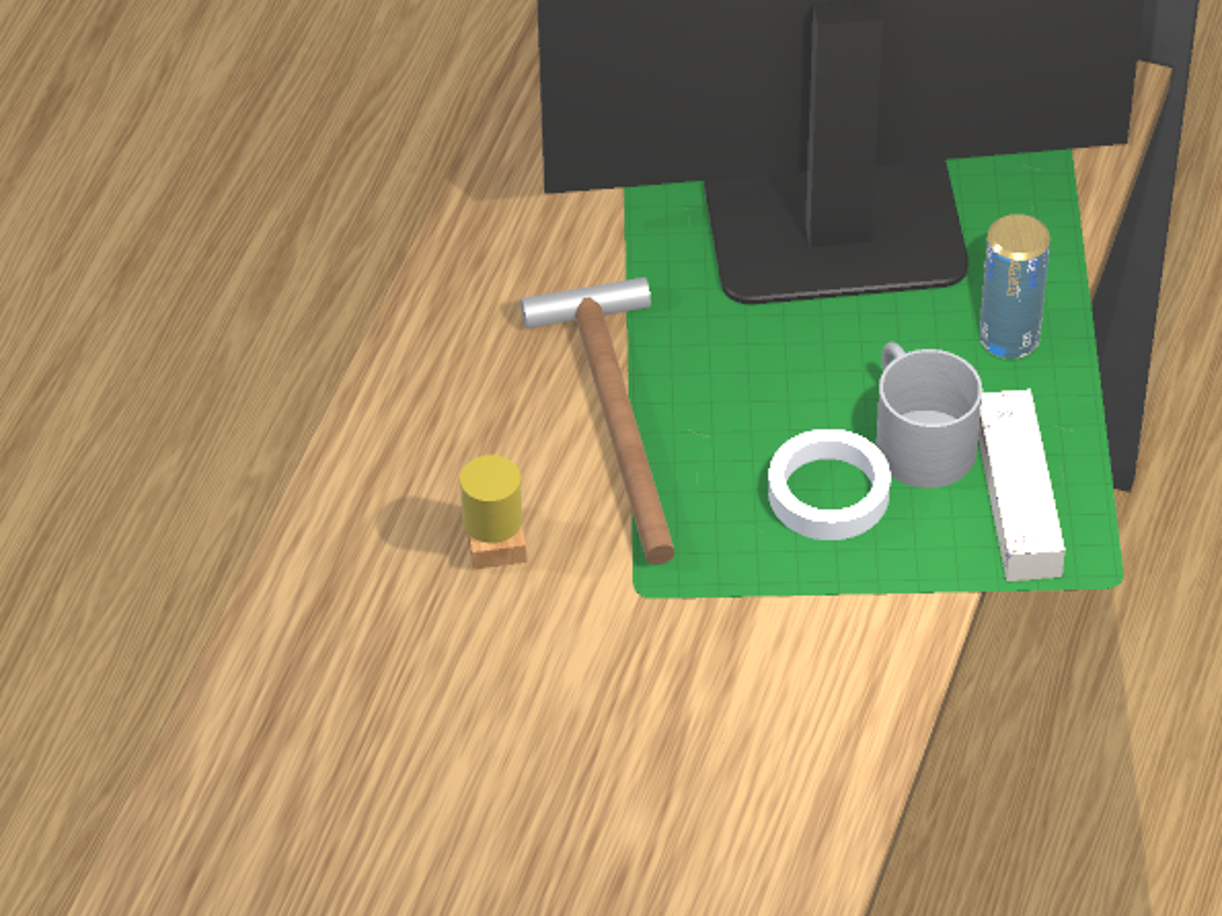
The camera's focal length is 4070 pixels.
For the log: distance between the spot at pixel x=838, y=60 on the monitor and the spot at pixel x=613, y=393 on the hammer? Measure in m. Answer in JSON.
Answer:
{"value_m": 0.34}
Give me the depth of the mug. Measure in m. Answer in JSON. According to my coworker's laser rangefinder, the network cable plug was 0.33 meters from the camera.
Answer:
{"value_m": 3.48}
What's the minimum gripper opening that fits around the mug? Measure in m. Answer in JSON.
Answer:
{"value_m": 0.08}
